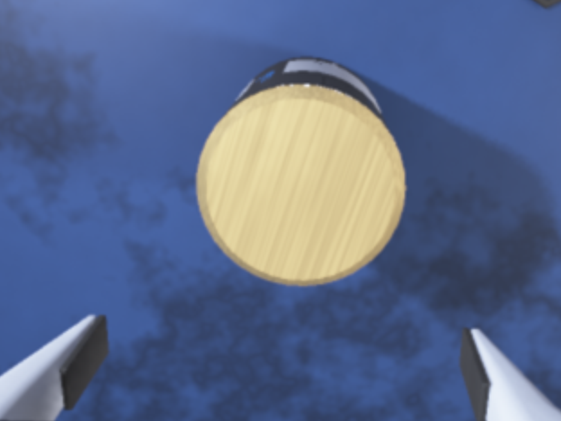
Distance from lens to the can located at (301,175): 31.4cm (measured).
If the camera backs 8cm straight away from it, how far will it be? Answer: 39.4cm.
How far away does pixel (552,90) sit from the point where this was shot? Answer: 43.6cm.
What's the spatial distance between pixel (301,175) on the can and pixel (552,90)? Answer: 21.6cm.
